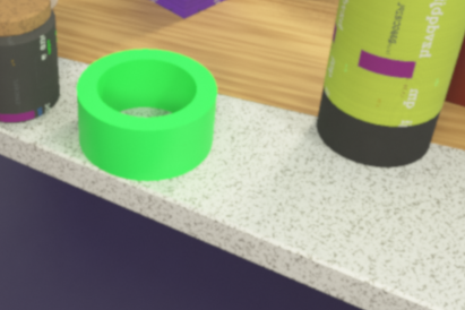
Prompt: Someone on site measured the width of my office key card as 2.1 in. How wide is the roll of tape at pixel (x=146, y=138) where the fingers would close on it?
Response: 3.9 in

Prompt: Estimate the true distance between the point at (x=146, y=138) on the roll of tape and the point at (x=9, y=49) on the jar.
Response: 4.9 in

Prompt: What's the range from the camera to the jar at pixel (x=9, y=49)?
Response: 23.2 in

